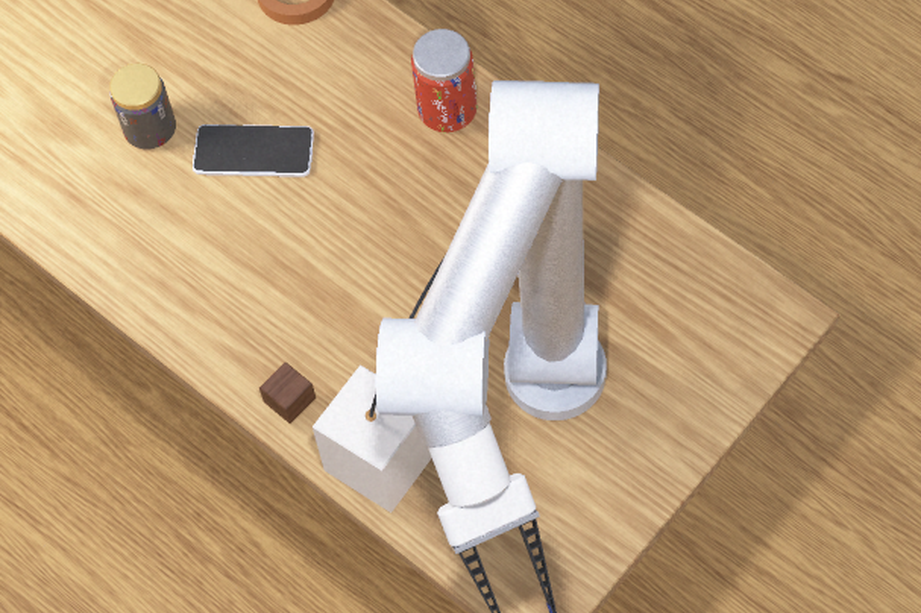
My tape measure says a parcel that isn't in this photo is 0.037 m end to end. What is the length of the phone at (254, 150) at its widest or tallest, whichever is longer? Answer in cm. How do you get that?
Distance ≈ 290.7 cm
Edge pixels: (195, 149), (311, 151)
Size in the image = √((311 - 195)² + (151 - 149)²) = 116 px
Focal length ≈ 2160 px
Real size = distance × size in the image / focal length = 290.7 × 116 / 2160 = 15.6 cm
